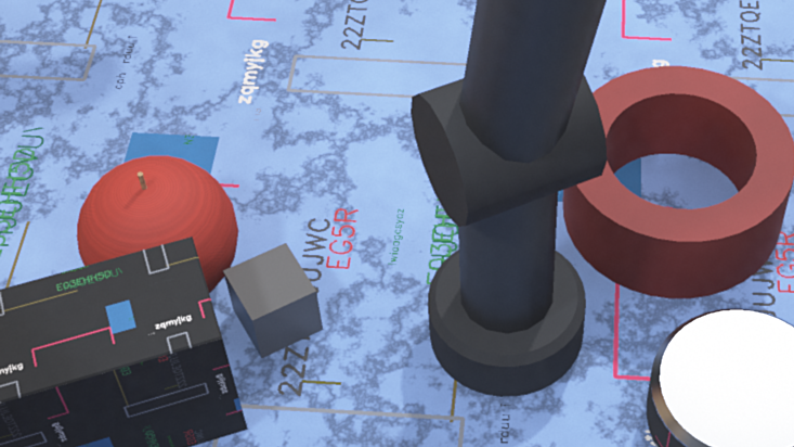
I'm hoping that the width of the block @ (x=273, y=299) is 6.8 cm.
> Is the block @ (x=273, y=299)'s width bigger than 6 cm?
no
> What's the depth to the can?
around 66.1 cm
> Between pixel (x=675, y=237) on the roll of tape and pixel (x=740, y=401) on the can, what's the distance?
around 8.8 cm
